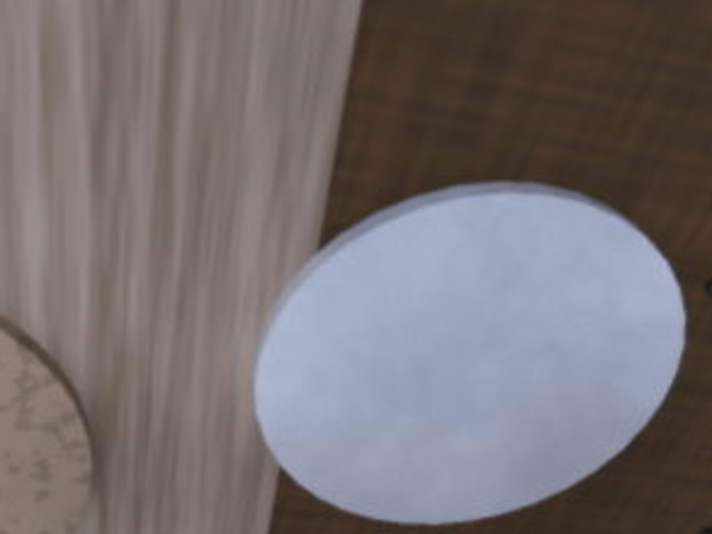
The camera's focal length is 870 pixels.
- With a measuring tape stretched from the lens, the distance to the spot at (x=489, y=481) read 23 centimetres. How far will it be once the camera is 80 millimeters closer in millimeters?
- That comes to 150 millimeters.
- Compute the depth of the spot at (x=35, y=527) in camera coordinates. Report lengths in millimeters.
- 212 millimeters.
